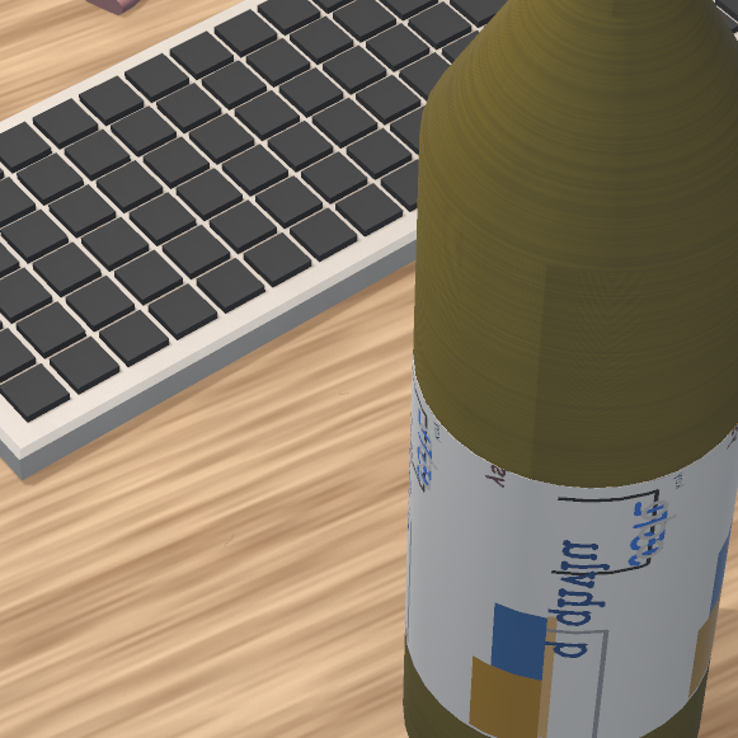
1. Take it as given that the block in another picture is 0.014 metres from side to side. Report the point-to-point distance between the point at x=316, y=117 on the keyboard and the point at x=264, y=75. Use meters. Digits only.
0.028
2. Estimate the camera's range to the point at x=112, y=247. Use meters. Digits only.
0.99
